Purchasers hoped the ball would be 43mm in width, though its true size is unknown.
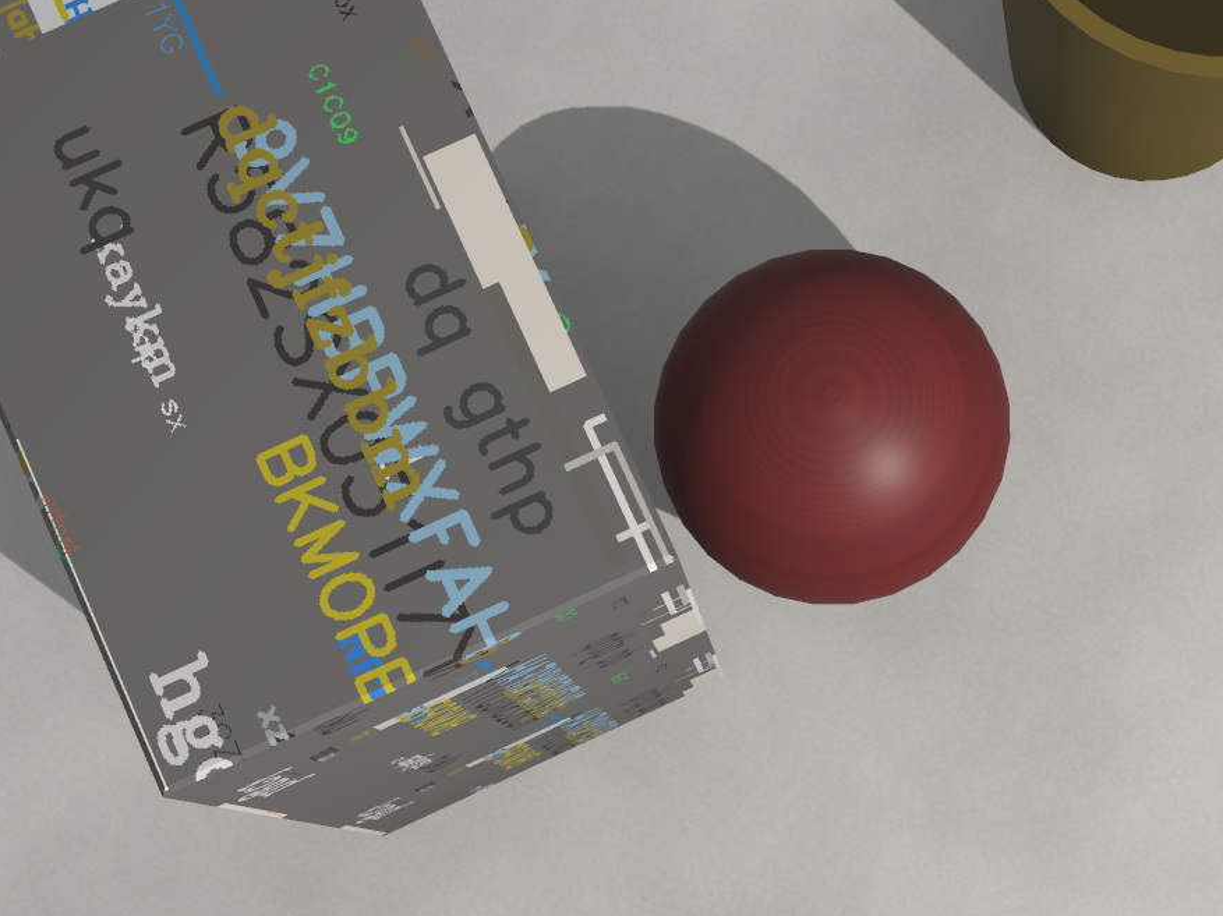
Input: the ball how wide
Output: 55mm.
